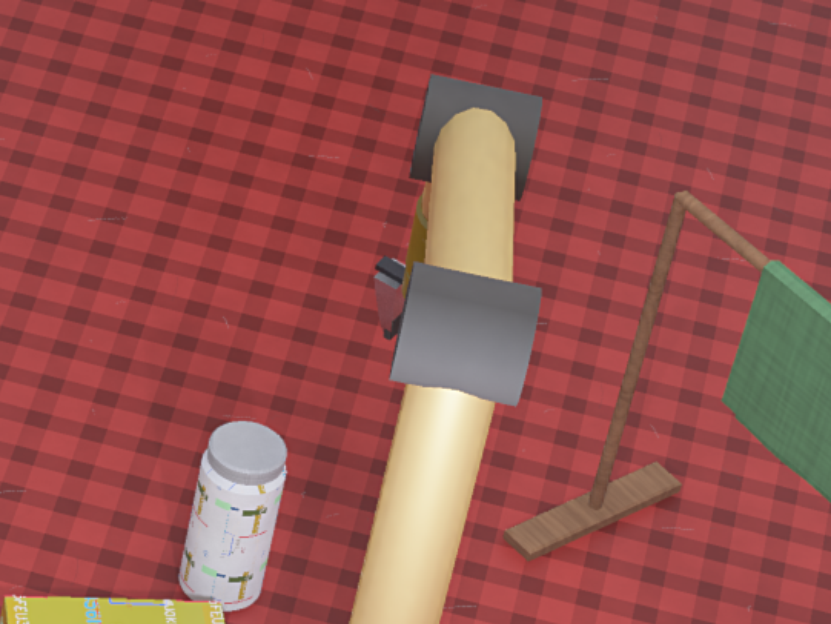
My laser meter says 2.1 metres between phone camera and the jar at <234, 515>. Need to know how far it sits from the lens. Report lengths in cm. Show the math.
Distance = 210.0 cm (your figure)
So the depth is 210.0 cm.
